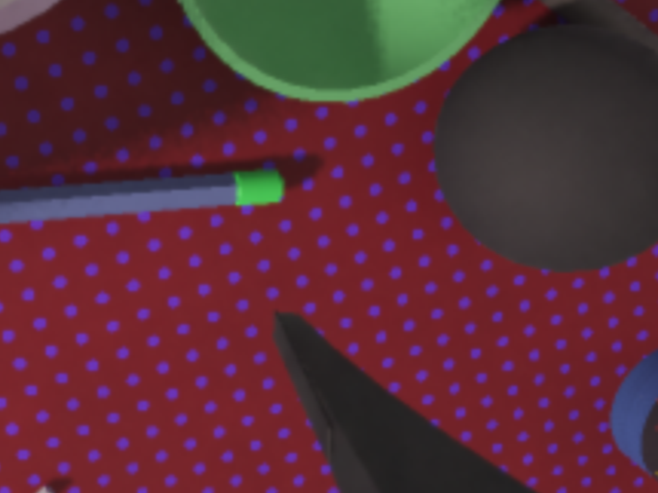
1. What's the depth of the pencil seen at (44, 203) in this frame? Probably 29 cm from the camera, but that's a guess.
25.2 cm
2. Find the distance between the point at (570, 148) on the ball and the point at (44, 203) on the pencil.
13.3 cm
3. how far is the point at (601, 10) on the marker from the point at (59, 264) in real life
17.2 cm
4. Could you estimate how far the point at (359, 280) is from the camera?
31.2 cm
